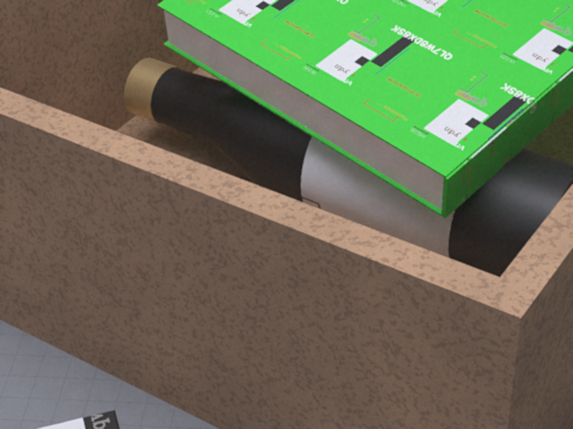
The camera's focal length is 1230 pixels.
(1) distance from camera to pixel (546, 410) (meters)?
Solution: 0.43 m
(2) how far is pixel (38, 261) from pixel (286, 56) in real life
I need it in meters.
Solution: 0.139 m
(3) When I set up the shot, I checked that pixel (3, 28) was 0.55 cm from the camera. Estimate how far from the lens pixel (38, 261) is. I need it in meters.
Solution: 0.498 m
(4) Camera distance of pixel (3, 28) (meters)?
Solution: It looks closer to 0.553 m, so I'd double-check that 0.55 cm.
